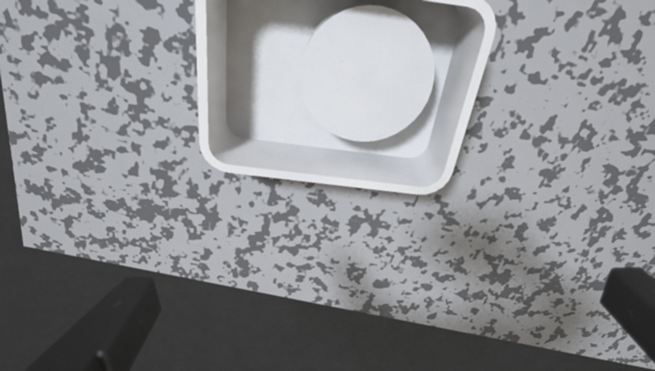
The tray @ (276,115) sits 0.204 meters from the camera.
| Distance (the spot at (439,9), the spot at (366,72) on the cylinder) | 0.046 meters |
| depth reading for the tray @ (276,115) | 0.204 meters |
